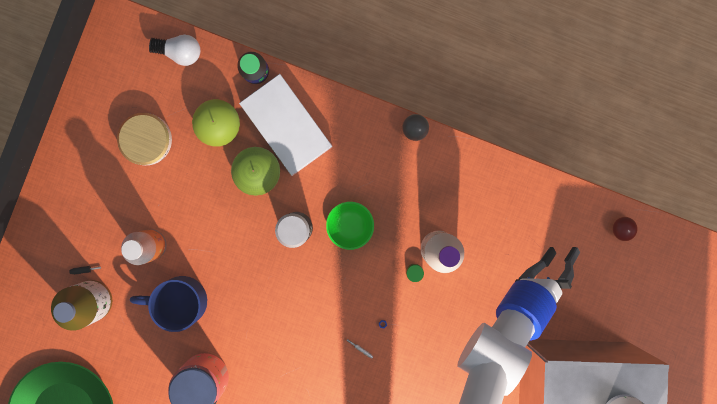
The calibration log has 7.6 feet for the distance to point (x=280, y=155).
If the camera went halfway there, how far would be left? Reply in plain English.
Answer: Going by the figure you gave, it's 3.8 feet.
